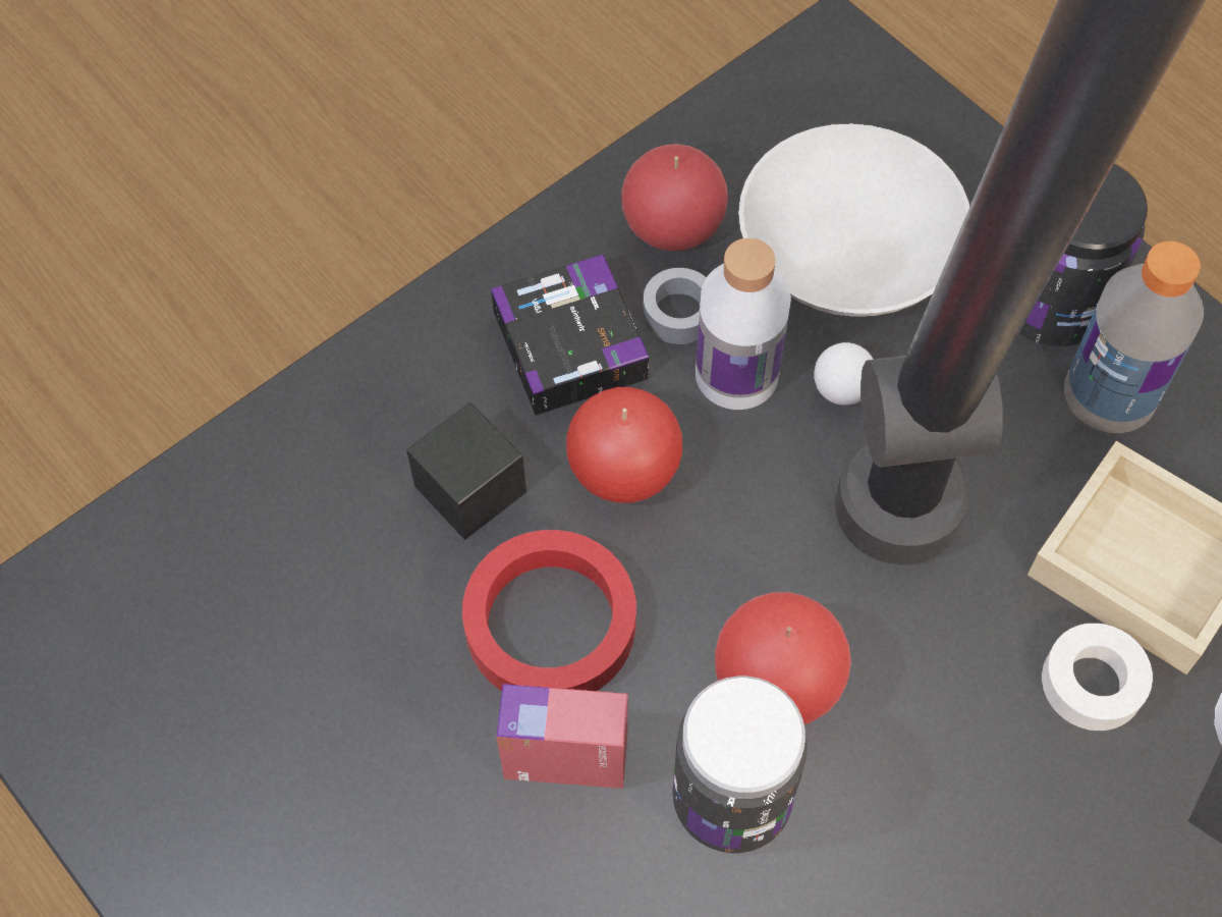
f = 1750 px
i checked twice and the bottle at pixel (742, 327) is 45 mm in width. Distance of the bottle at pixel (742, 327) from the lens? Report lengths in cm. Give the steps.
True size ≈ 4.5 cm (your figure)
Endpoints: (698, 320), (786, 327)
Size in the image = sqrt((786 - 698)^2 + (327 - 320)^2) = 88 px
Depth = focal length * true size / size in the image = 1750 * 4.5 / 88 = 89.5 cm
